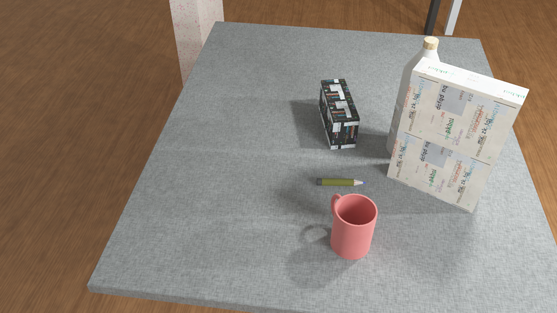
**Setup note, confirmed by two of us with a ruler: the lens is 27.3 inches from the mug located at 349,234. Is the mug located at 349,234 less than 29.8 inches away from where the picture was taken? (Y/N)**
Y

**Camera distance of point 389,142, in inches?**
35.8 inches

